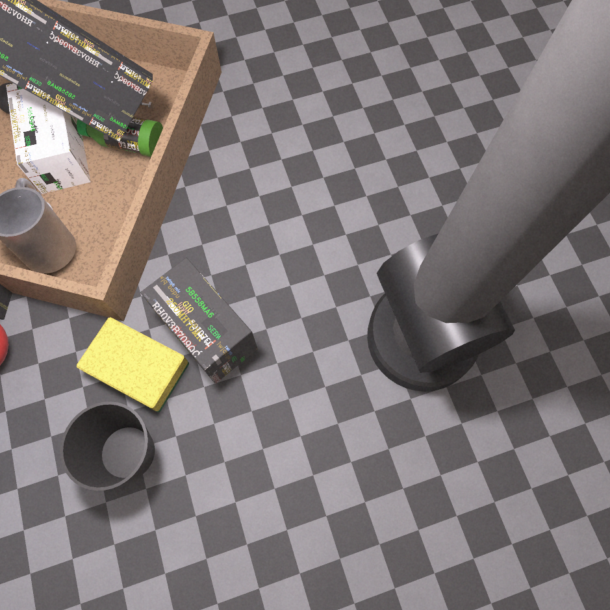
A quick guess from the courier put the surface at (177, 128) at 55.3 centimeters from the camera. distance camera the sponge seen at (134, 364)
66.3 centimeters.
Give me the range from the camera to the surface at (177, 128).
73.3 centimeters.
